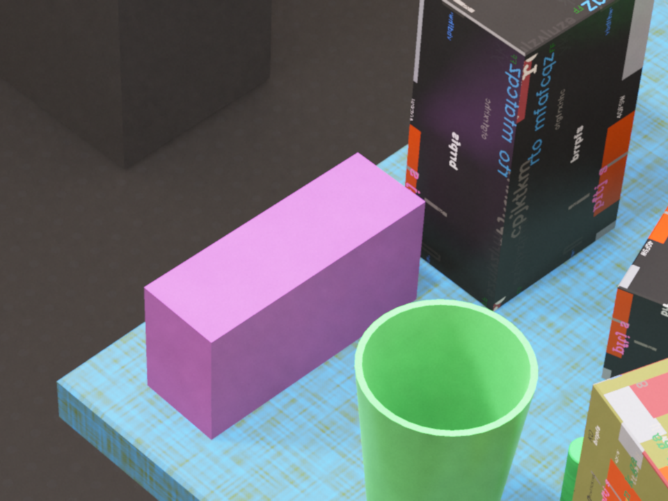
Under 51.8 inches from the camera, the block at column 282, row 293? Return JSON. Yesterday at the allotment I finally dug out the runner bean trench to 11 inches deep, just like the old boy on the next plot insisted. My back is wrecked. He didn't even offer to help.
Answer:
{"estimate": true}
